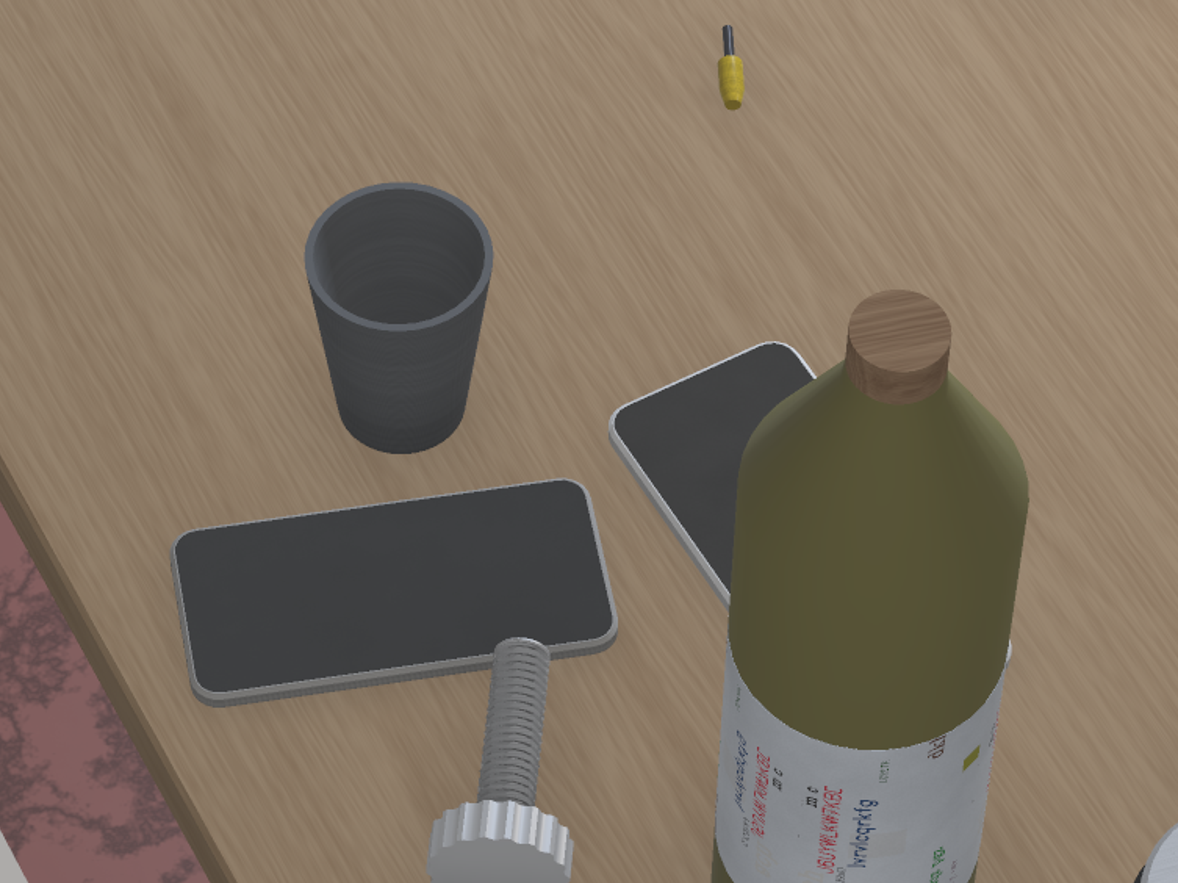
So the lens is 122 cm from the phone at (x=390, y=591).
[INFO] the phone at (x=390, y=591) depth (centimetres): 122
